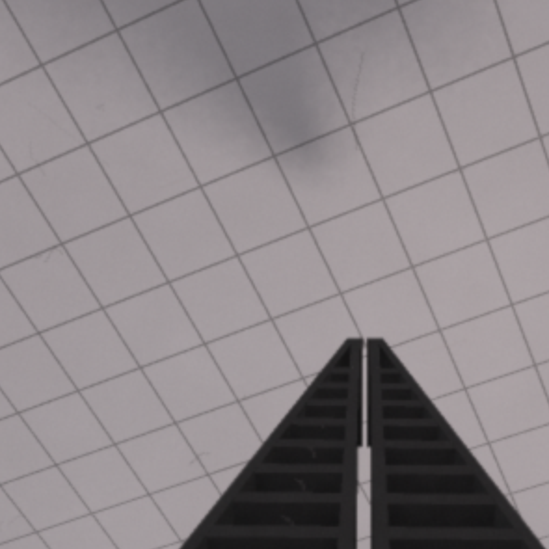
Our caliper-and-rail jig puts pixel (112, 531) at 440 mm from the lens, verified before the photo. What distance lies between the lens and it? 440 mm
